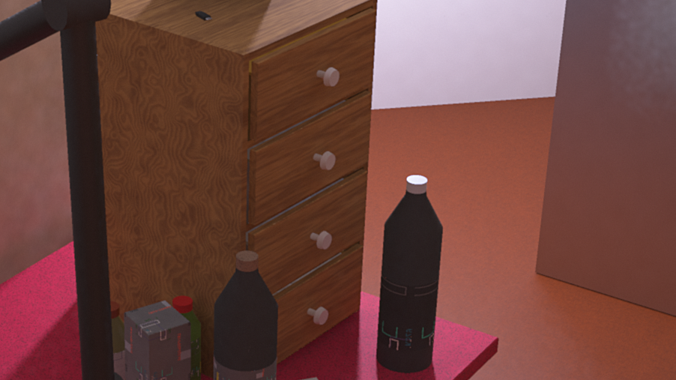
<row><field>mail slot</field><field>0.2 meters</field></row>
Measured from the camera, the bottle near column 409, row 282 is 2.39 meters away.
